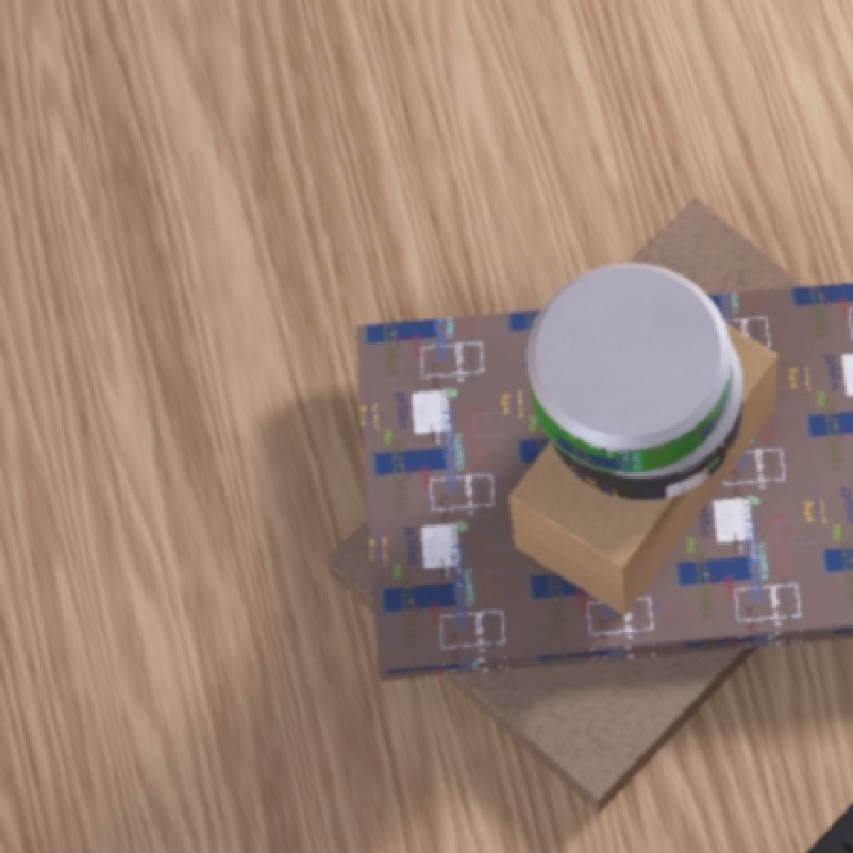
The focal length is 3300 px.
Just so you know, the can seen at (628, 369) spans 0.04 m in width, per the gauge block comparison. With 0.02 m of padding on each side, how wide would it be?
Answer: 0.08 m.
